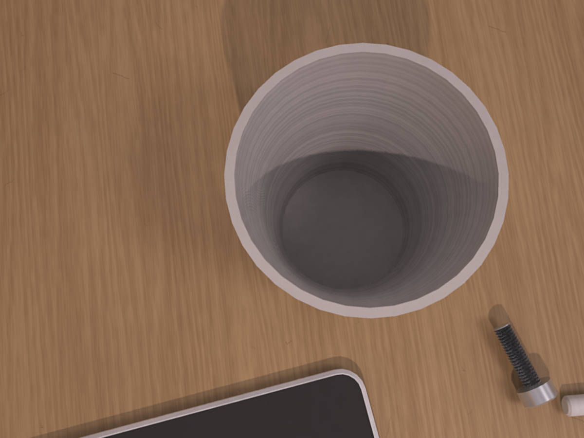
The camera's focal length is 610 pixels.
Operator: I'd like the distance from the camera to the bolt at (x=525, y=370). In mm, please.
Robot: 255 mm.
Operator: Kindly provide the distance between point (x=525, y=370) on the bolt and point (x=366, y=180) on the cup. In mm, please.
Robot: 105 mm.
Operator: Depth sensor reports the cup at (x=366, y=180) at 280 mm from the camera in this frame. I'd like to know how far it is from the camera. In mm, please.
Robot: 280 mm.
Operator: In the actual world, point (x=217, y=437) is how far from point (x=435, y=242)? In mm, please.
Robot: 120 mm.
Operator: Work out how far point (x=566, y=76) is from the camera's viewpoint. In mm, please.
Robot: 294 mm.
